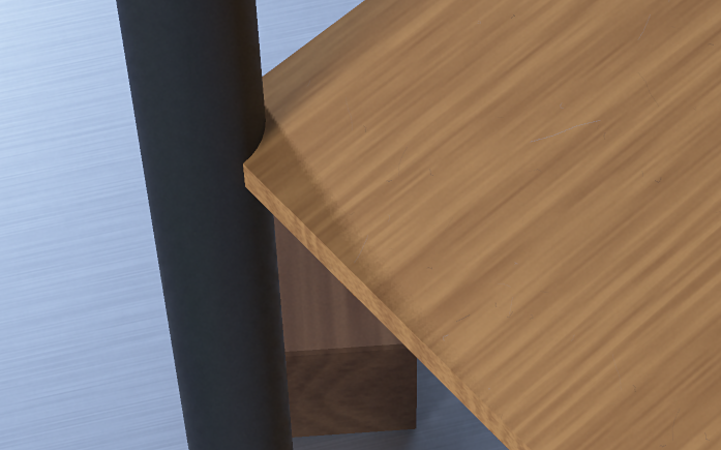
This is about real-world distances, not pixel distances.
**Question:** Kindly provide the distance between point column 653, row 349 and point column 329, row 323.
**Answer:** Just about 9.1 inches.

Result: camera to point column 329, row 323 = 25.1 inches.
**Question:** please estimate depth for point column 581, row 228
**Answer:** The camera is 16.6 inches from point column 581, row 228.

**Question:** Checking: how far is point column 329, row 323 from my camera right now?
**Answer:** 25.1 inches.

